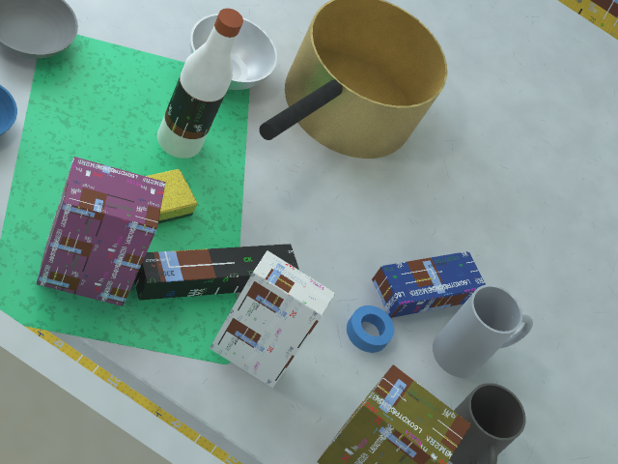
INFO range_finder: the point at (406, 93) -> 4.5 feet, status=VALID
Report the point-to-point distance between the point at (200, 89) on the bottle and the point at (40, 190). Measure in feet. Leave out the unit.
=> 0.6
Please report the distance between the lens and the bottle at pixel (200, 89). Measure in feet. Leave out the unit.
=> 3.7
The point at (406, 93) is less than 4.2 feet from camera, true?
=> No
